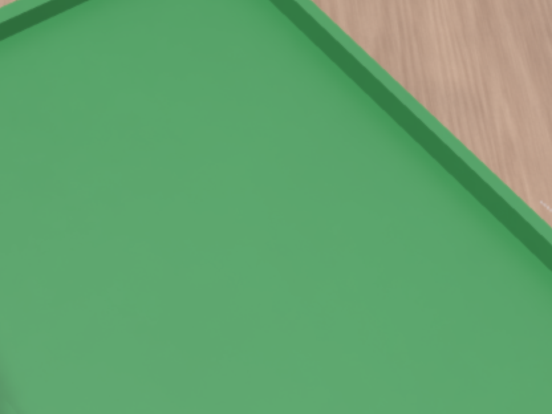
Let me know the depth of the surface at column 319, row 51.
Along the camera's viewing axis, the surface at column 319, row 51 is 34.4 centimeters out.
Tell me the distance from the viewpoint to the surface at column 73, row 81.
The z-distance from the camera to the surface at column 73, row 81 is 31.5 centimeters.
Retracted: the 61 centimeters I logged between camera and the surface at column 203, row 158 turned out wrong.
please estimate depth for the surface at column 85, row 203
The surface at column 85, row 203 is at a depth of 29.5 centimeters.
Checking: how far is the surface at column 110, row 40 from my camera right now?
The surface at column 110, row 40 is at a depth of 32.6 centimeters.
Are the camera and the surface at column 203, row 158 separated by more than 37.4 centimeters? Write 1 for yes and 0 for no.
0
